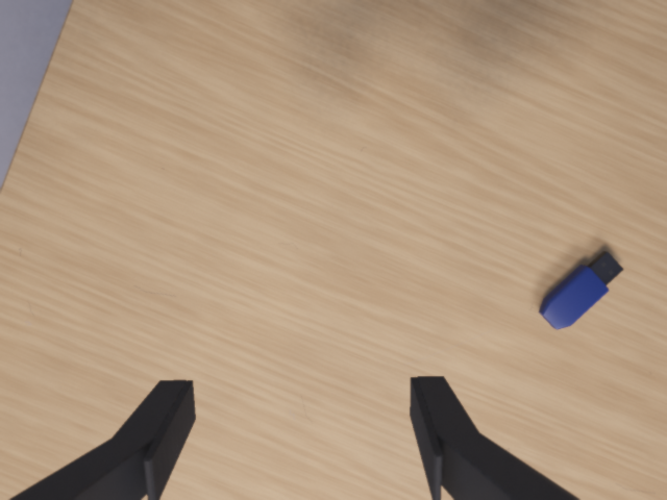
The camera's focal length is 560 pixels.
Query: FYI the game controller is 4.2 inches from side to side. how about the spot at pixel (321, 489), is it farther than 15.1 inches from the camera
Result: no
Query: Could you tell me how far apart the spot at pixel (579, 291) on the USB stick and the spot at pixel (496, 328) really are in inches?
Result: Roughly 1.7 inches in a straight line.
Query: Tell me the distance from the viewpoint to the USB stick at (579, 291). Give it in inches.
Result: It's 10.5 inches away.
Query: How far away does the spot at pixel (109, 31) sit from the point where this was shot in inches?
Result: Estimated at 10.4 inches.
